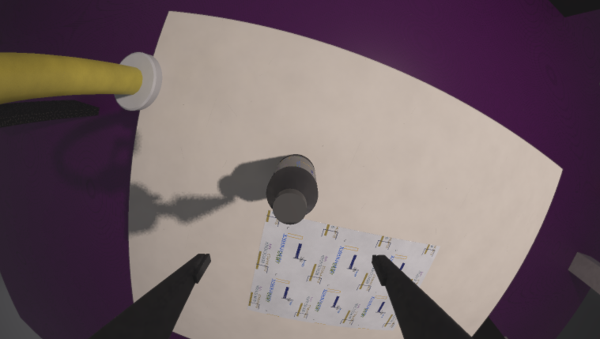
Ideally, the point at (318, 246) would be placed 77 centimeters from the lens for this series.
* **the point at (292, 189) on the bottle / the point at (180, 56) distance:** 26.4 centimeters
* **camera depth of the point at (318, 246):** 37.5 centimeters
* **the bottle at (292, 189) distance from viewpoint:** 22.7 centimeters
